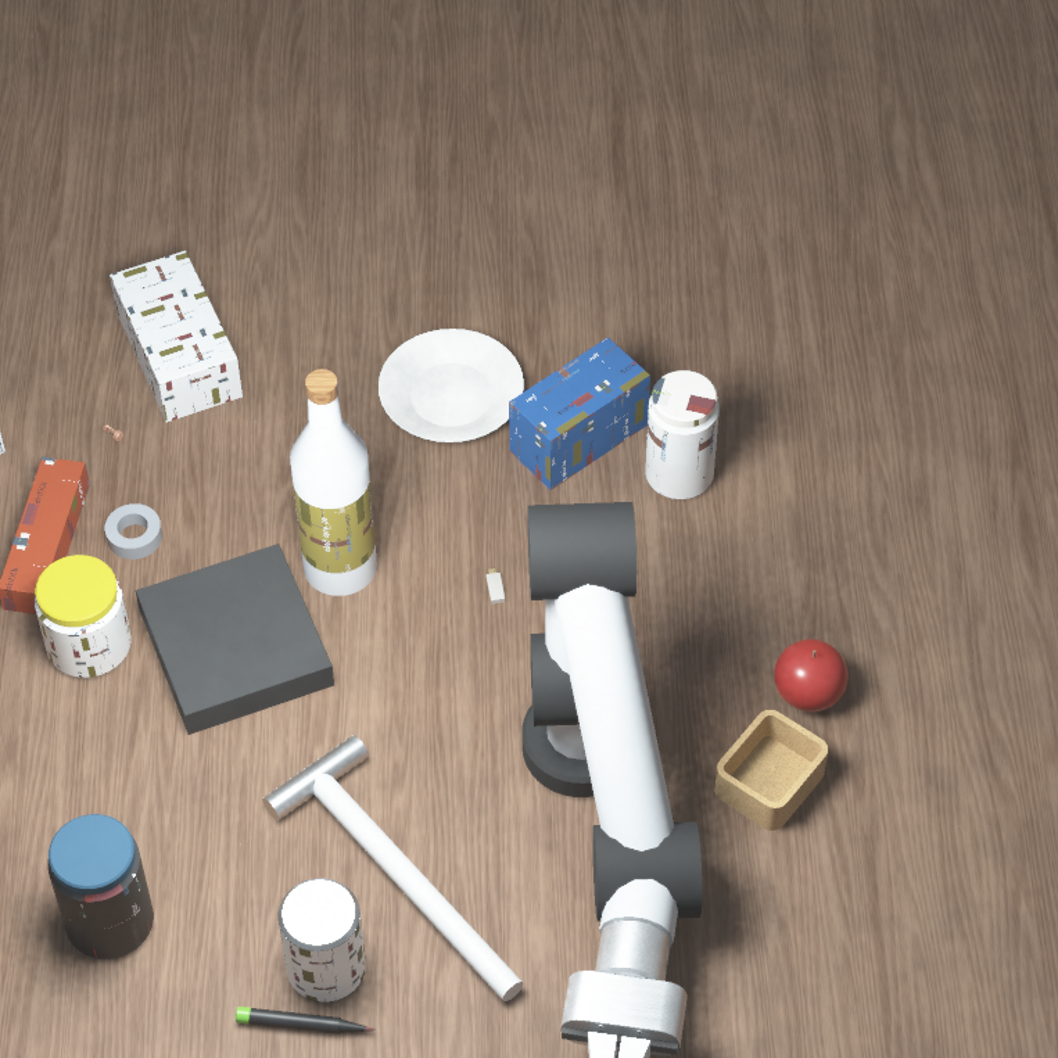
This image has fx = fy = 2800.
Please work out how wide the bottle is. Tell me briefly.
0.07 m
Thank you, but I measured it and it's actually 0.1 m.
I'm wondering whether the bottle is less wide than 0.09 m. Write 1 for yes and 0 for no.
0
